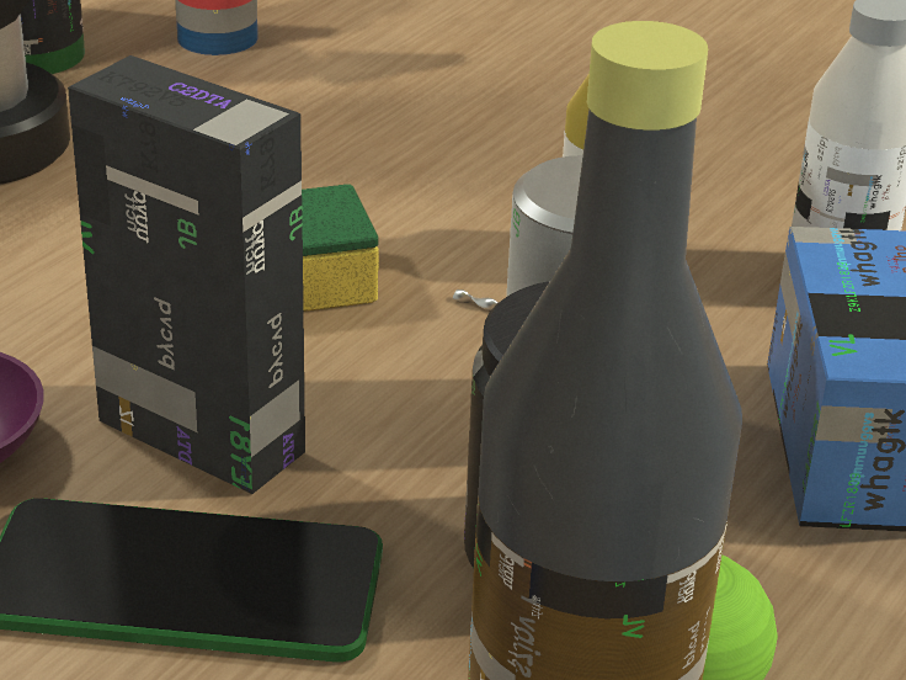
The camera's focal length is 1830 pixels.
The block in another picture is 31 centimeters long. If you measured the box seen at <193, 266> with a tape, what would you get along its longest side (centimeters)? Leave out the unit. 17.6
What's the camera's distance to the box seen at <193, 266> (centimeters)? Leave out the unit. 75.6
